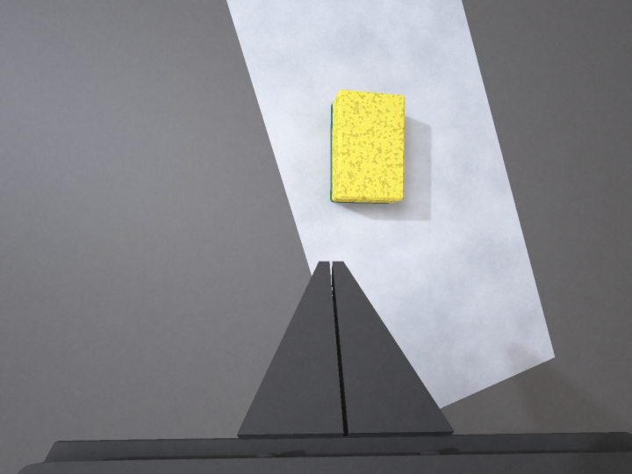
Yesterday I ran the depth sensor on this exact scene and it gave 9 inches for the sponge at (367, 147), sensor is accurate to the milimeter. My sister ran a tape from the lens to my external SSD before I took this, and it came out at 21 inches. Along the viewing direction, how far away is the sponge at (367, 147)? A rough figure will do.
9 inches

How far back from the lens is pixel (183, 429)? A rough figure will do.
9 inches

